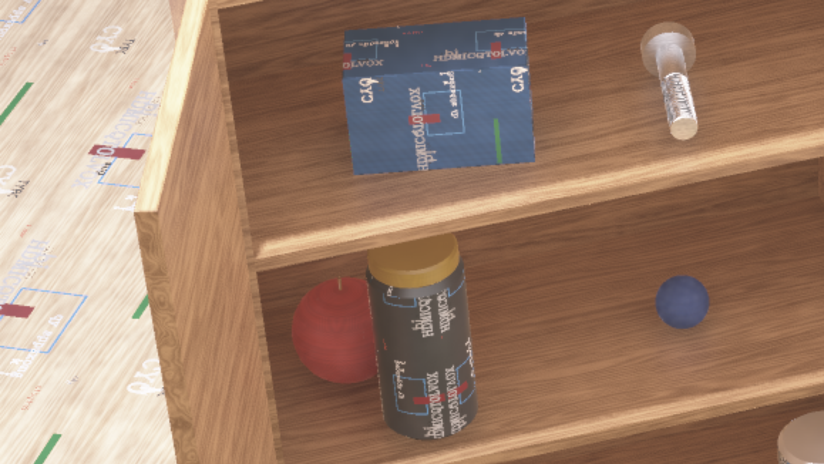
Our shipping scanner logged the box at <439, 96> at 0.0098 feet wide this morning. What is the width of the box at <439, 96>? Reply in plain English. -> I think there's been a mix-up: it looks like 0.4 feet, not 0.0098 feet.
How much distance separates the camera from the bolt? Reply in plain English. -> Around 7.5 feet.
